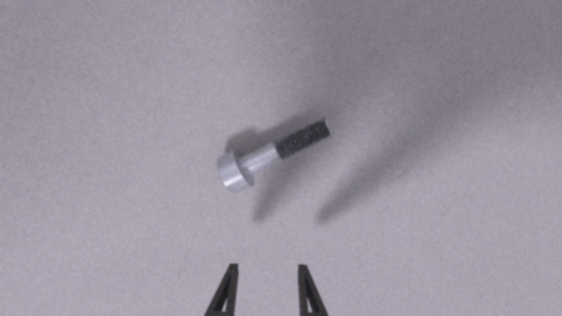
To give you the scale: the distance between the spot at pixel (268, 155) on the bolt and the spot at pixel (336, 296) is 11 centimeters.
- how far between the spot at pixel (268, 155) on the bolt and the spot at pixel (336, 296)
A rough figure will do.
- 11 centimeters
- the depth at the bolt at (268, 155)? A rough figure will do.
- approx. 19 centimeters
